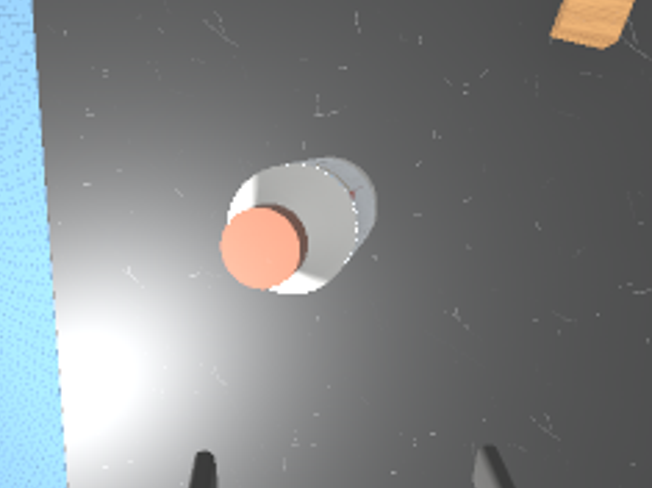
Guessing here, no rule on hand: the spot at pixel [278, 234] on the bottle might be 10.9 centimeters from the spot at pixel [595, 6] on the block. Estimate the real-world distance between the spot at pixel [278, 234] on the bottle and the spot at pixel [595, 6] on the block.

17.9 centimeters

